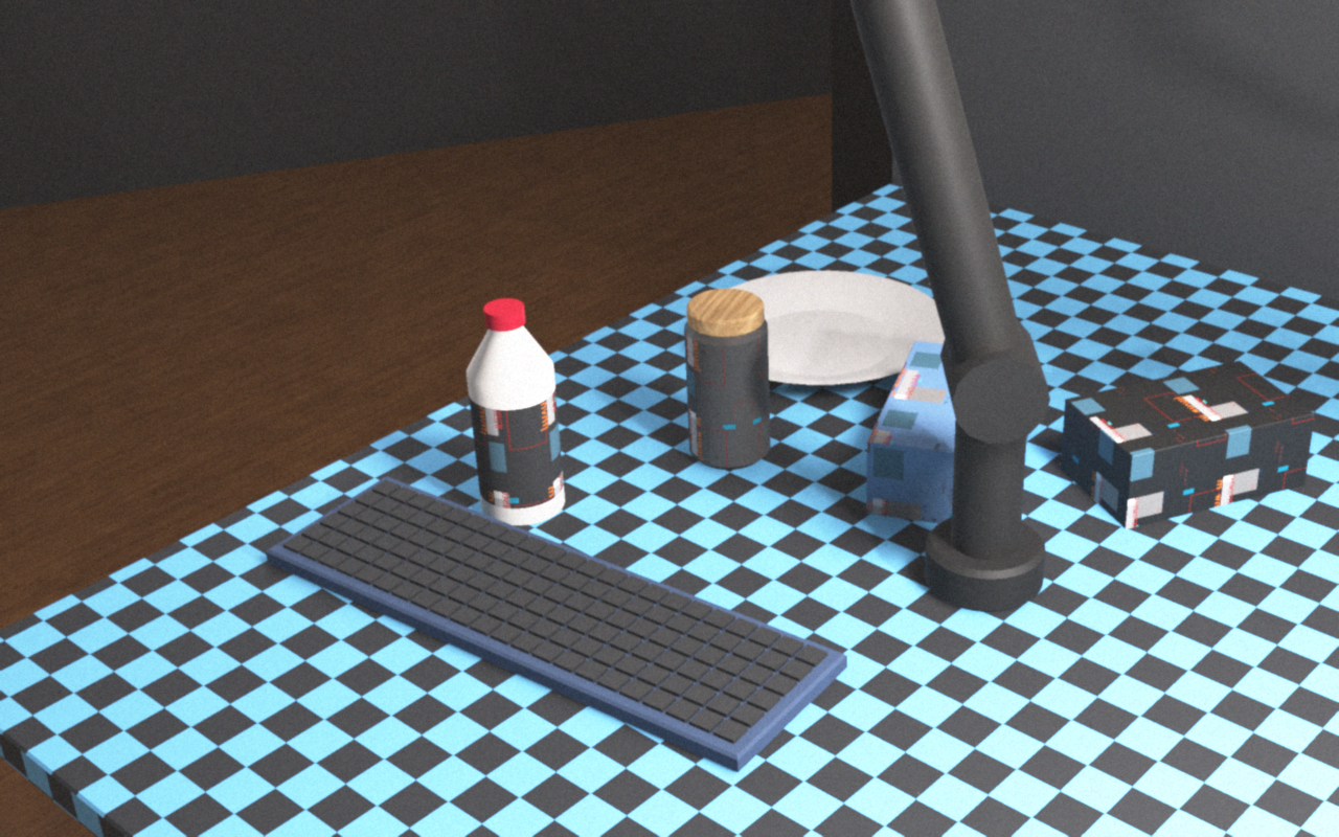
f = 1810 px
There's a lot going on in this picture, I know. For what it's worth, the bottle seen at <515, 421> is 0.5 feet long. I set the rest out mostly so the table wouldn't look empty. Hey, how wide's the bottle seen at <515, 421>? 0.2 feet wide.
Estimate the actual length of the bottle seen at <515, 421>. 0.5 feet.
